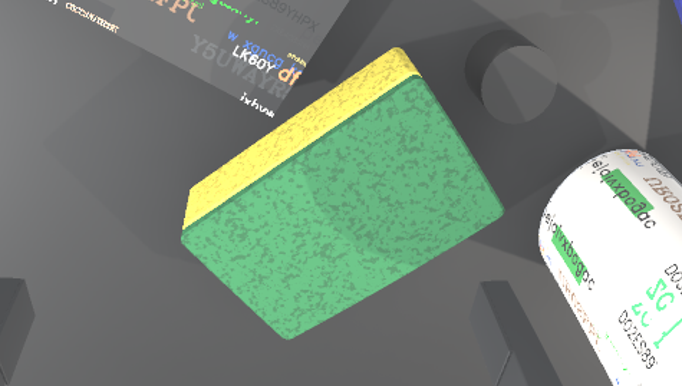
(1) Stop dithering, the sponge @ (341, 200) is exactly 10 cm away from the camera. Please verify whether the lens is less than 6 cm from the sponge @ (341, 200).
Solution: No
